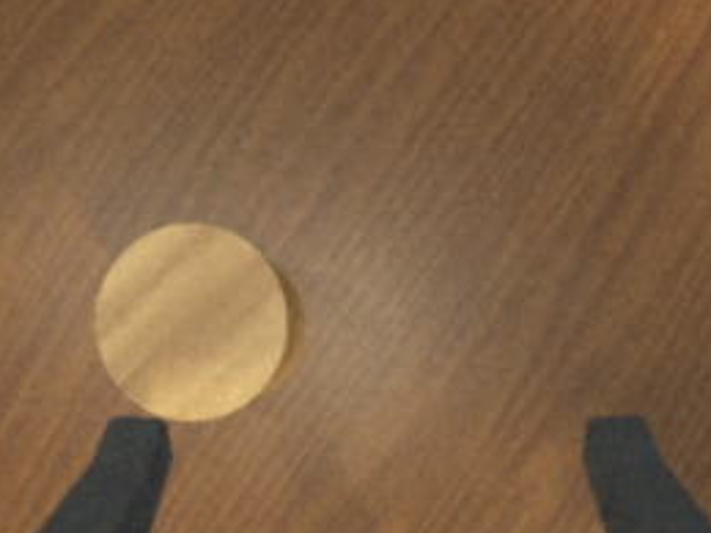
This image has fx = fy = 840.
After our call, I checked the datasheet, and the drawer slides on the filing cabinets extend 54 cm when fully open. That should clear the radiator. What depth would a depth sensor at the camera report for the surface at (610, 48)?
20.2 cm.
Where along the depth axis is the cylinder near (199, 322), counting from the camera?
Depth: 14.2 cm.
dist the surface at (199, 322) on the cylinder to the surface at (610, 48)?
~12.7 cm
